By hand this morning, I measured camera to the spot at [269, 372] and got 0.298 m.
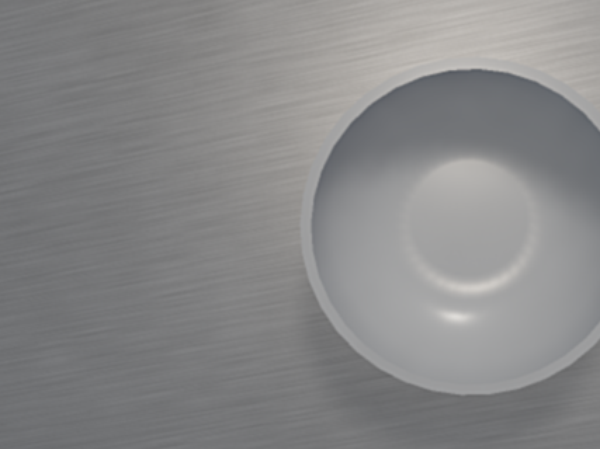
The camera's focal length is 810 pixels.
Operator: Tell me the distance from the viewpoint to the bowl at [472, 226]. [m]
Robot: 0.271 m
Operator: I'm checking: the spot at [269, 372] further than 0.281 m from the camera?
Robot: Yes
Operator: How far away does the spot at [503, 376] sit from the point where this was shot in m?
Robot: 0.252 m
